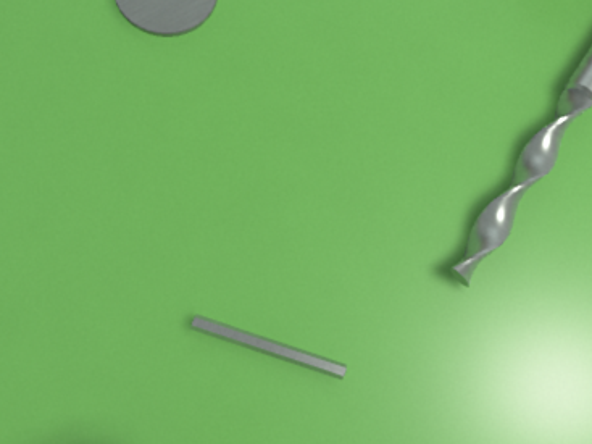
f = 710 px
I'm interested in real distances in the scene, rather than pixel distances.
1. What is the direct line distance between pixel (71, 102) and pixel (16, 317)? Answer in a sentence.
It comes to 1.9 inches.
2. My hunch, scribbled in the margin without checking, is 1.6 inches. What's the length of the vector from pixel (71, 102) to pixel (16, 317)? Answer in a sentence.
The distance is about 1.9 inches.
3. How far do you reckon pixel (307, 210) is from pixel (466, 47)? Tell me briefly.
Close to 2.2 inches.
